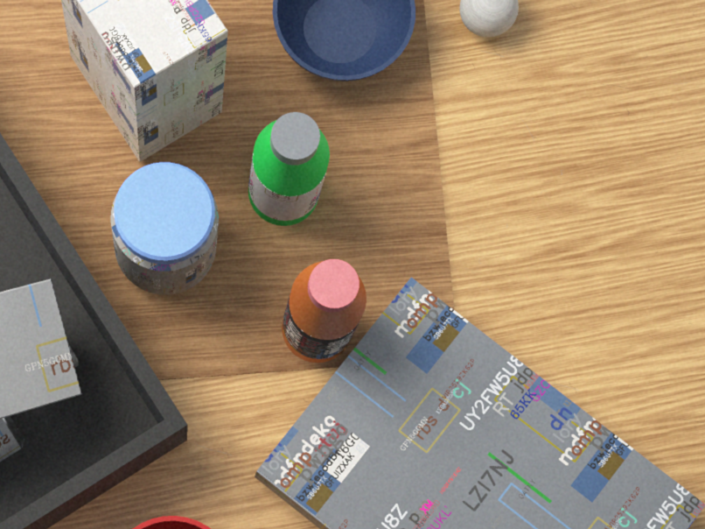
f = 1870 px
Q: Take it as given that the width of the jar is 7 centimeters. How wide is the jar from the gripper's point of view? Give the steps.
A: Physical size = 7.0 cm (your figure)
No estimate is needed, so the answer is 7.0 cm.
